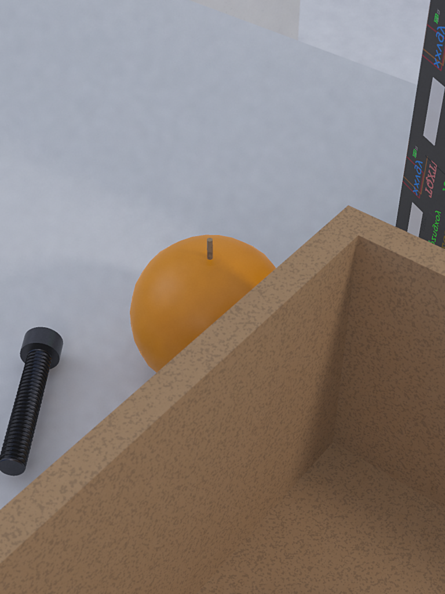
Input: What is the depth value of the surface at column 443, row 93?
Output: approximately 42.5 cm
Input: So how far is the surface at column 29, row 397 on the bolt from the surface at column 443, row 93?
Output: approximately 22.4 cm
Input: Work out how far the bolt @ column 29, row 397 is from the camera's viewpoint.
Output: approximately 43.3 cm
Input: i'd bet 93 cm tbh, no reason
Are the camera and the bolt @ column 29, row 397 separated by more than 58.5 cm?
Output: nope
